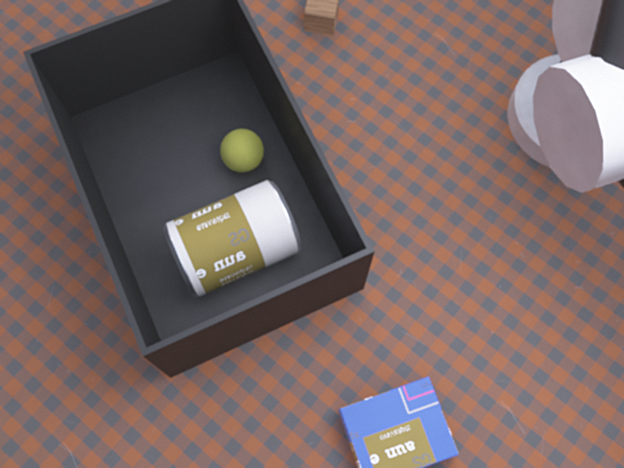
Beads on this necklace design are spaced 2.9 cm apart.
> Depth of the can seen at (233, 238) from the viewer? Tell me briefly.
The distance from the camera to the can seen at (233, 238) is 63.1 cm.
